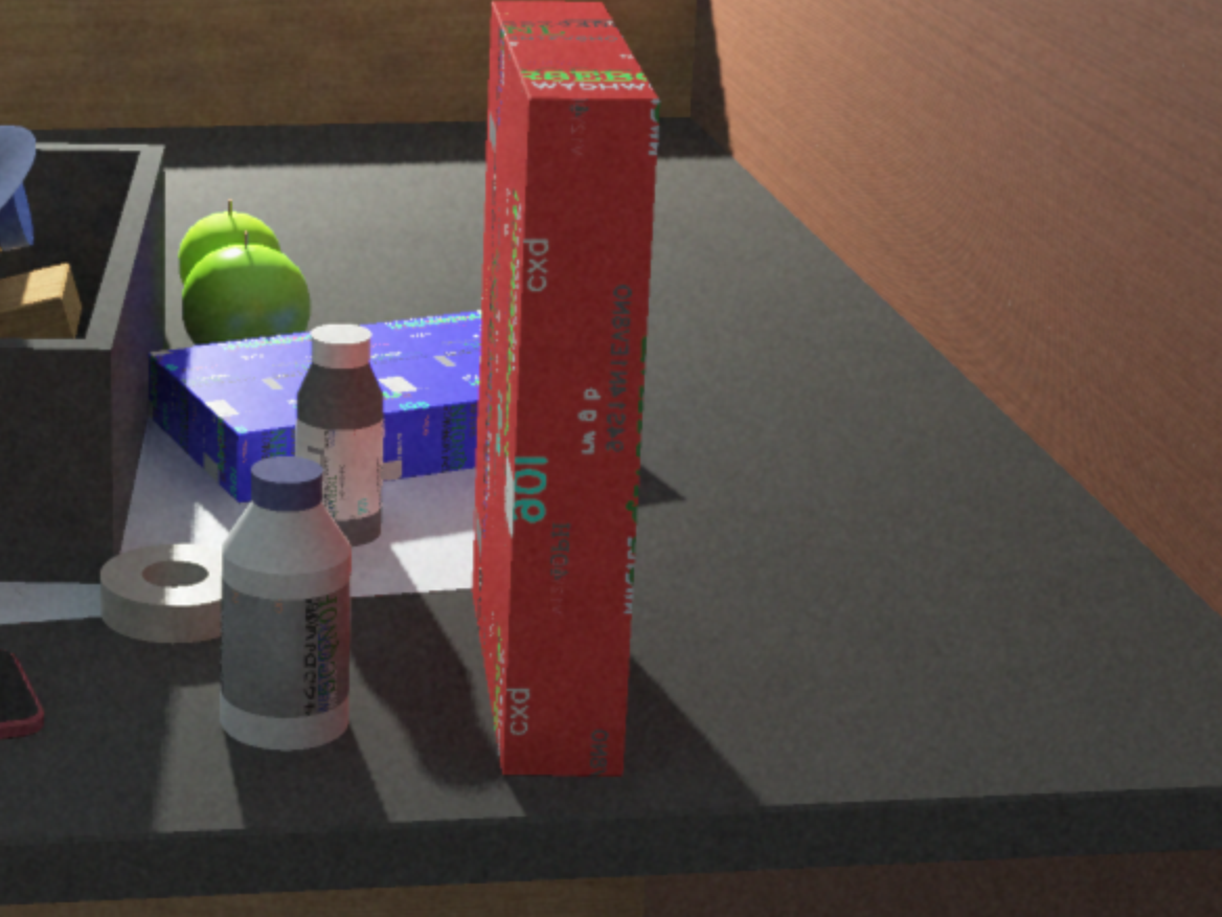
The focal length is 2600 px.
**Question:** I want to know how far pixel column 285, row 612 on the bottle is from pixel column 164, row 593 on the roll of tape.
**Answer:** around 5.3 inches

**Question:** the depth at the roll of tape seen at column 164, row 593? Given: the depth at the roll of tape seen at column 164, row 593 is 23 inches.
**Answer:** 23 inches

